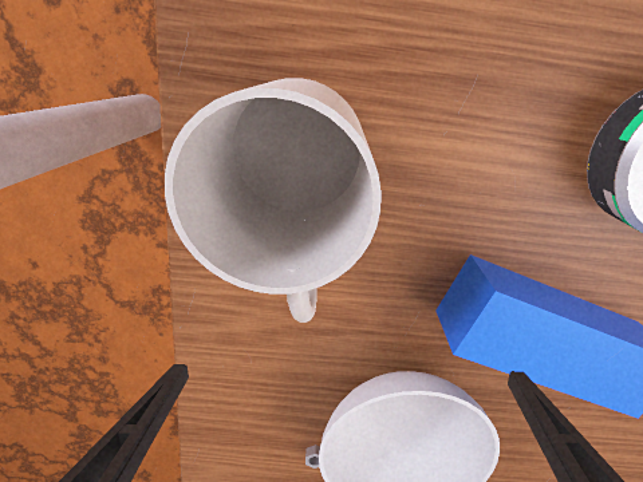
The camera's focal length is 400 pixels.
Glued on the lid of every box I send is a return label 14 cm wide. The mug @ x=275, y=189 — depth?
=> ~24.1 cm
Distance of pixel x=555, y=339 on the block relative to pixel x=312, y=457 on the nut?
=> ~22.5 cm
